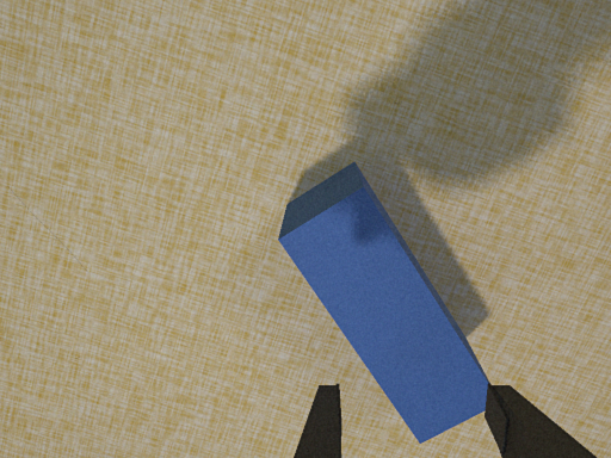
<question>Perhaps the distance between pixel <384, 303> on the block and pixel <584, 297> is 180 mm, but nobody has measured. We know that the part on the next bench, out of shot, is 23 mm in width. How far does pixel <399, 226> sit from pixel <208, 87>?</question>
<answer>Approx. 127 mm.</answer>
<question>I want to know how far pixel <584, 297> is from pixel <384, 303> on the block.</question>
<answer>Approx. 140 mm.</answer>
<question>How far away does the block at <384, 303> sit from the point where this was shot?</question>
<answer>Approx. 247 mm.</answer>
